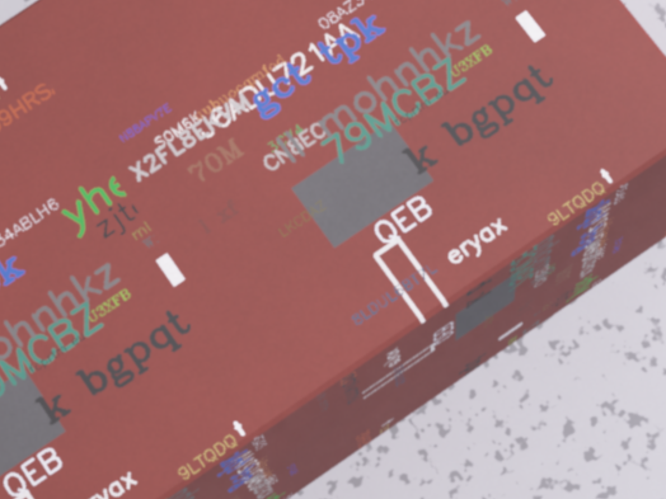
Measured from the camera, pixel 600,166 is 31.7 cm away.
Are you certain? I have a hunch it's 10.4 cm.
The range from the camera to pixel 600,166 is 31.7 cm.
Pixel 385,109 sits 32.2 cm from the camera.
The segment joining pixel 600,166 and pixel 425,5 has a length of 3.9 cm.
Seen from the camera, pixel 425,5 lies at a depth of 32.6 cm.
